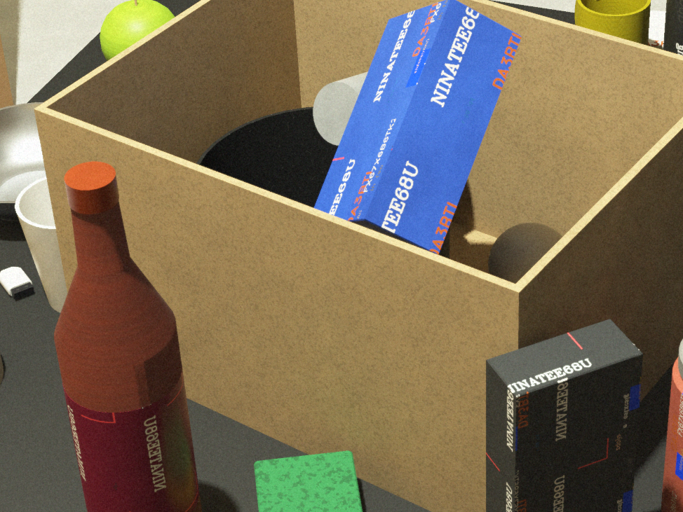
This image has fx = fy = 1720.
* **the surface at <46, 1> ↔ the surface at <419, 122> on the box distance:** 2.11 m
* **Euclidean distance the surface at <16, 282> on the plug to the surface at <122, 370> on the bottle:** 0.39 m
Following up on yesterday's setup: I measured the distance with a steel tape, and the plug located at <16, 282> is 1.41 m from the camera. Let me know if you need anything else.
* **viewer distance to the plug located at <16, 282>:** 1.41 m
